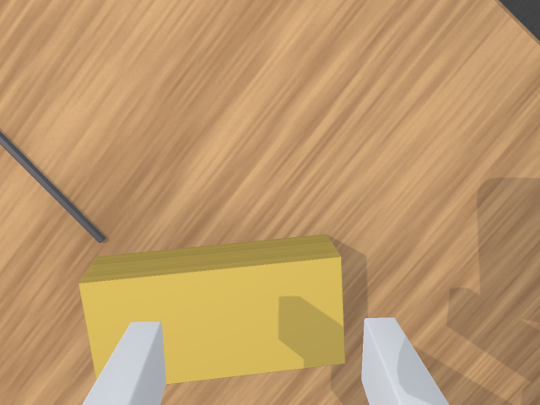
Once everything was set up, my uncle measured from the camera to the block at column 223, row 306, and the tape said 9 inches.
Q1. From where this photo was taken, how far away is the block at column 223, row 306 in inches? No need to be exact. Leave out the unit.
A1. 9

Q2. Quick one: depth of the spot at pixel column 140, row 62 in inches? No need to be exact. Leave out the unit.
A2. 9

